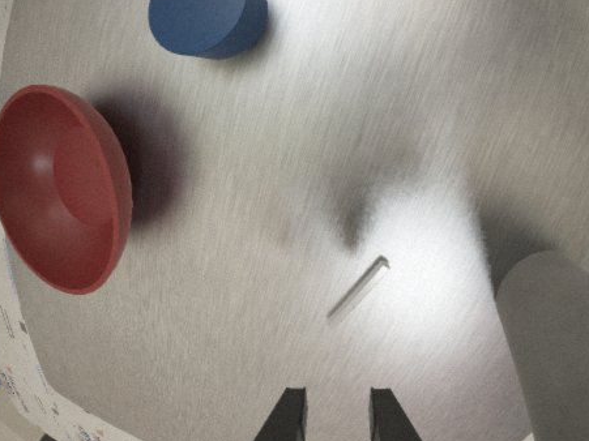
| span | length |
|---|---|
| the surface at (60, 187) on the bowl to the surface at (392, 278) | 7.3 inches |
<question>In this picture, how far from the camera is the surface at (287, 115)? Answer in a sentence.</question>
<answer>Along the camera's viewing axis, the surface at (287, 115) is 5.2 inches out.</answer>
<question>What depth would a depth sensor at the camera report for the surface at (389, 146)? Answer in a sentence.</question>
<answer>The distance between the lens and the surface at (389, 146) is 5 inches.</answer>
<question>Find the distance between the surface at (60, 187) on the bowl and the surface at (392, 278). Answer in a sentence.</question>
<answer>Measured in 3D, the distance from the surface at (60, 187) on the bowl to the surface at (392, 278) is 7.3 inches.</answer>
